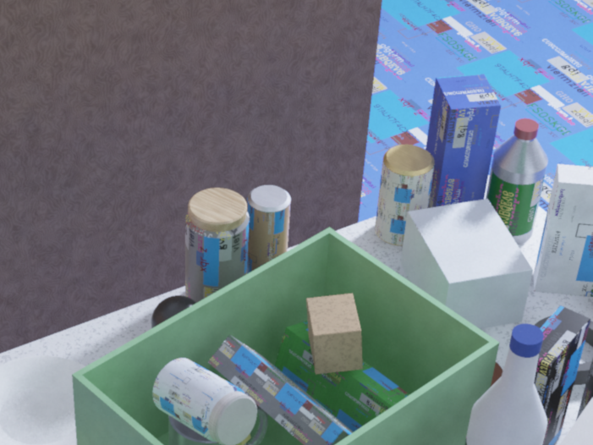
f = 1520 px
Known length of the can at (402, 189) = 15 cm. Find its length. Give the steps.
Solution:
True size ≈ 15.0 cm (as stated)
No estimate is needed, so the answer is 15.0 cm.
